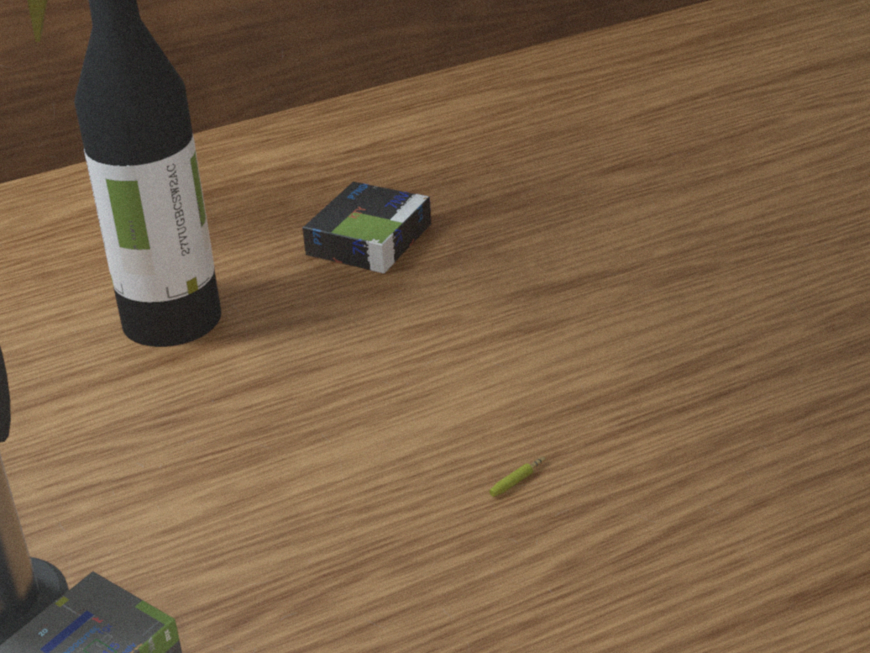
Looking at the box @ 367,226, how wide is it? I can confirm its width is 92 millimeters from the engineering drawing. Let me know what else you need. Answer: 92 millimeters
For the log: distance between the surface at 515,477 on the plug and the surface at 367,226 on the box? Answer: 326 millimeters
